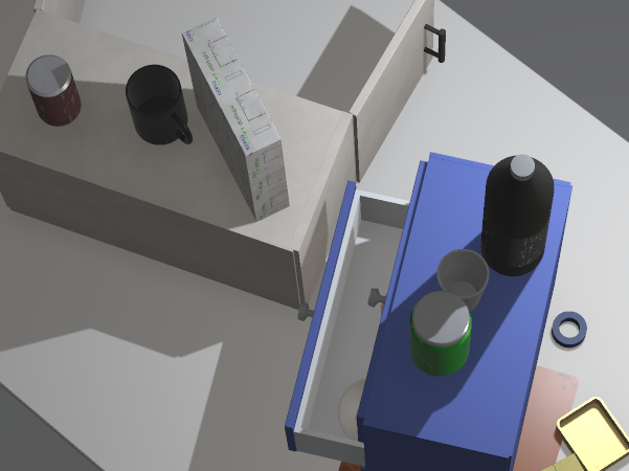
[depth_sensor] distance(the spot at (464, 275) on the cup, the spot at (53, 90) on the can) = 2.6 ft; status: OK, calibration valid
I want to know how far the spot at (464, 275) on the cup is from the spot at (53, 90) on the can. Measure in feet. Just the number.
2.6
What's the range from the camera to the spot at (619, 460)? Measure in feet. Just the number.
14.7
